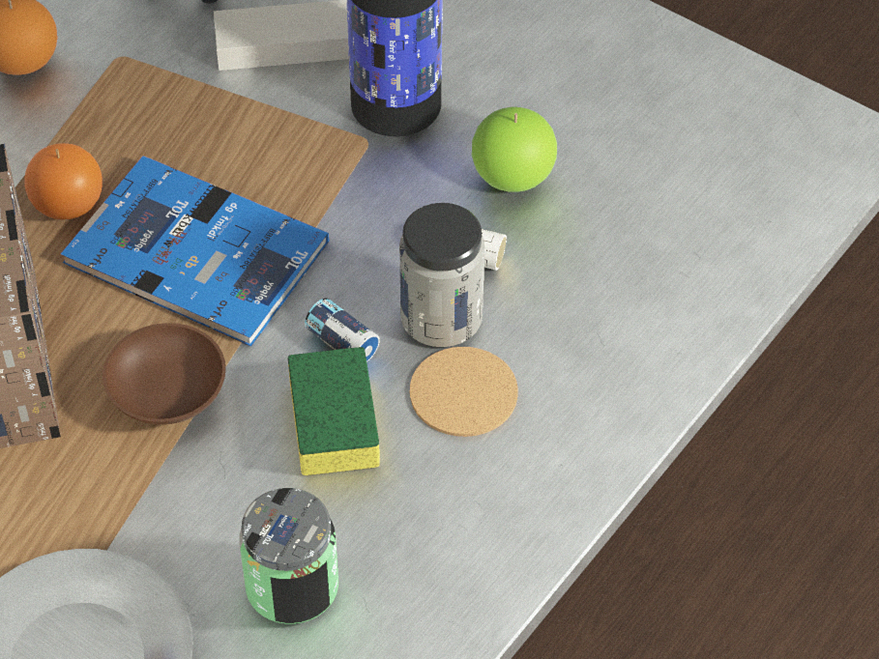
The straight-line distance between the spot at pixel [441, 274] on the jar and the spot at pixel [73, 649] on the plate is 0.44 metres.
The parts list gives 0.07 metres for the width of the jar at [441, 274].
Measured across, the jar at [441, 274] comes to 0.07 metres.
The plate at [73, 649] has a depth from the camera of 1.66 metres.
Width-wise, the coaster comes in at 0.09 metres.
